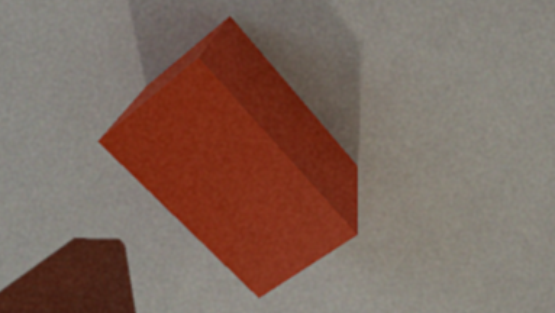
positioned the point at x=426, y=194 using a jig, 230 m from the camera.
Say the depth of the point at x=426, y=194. That 230 m doesn't fit this picture. I'd estimate 226 mm.
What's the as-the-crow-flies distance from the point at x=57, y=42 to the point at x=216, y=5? about 54 mm
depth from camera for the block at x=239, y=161 about 178 mm
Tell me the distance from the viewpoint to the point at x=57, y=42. about 218 mm
